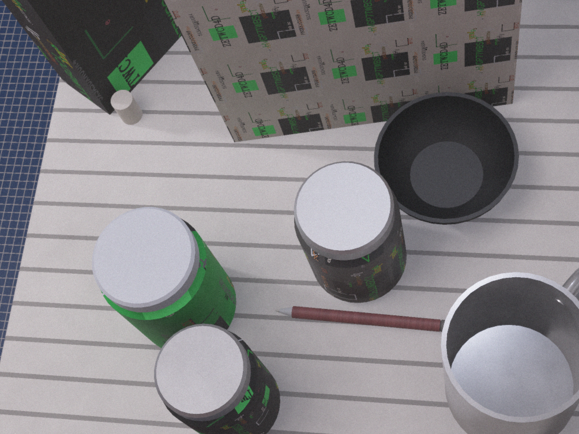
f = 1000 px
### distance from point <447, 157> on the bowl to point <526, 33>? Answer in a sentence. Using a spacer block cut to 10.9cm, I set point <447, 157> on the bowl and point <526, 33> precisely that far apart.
I get 10.9cm.

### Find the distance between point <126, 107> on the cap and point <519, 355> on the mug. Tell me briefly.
30.8cm

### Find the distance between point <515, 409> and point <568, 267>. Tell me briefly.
9.6cm

